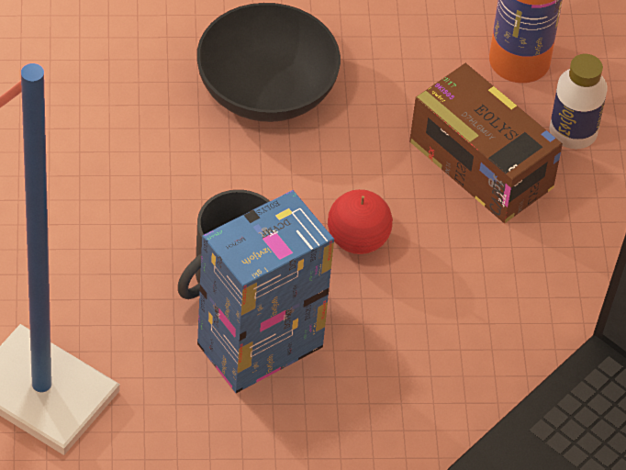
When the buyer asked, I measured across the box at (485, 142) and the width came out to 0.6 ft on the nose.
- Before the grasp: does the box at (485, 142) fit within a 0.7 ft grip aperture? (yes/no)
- Yes.
